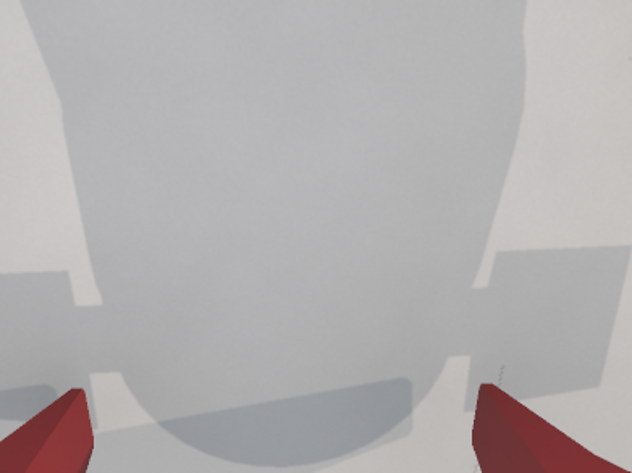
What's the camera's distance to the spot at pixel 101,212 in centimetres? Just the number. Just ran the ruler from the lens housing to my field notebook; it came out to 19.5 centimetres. 10.9
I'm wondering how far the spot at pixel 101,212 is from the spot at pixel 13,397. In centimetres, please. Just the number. 4.7
